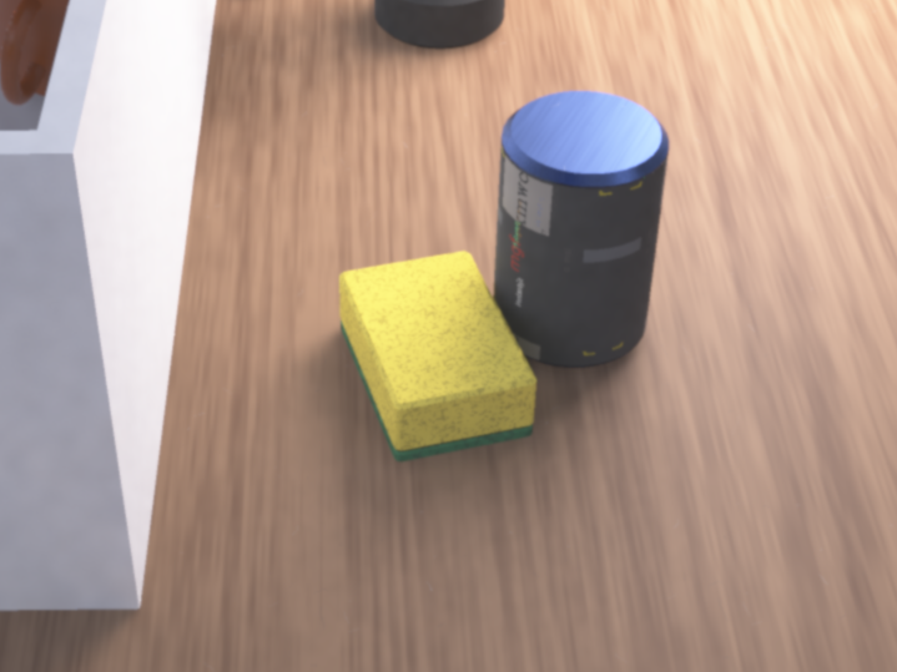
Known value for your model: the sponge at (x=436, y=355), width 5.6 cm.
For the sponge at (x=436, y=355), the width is 5.6 cm.
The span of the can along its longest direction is 10.1 cm.
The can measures 5.8 cm across.
